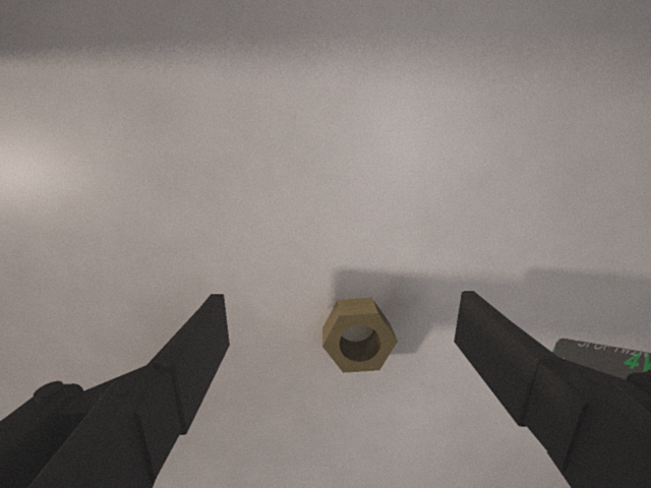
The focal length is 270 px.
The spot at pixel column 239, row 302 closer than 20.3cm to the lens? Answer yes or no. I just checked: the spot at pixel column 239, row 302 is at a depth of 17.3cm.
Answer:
yes
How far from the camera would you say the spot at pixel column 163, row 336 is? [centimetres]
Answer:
17.9cm
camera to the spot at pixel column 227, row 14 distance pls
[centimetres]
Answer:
13.4cm
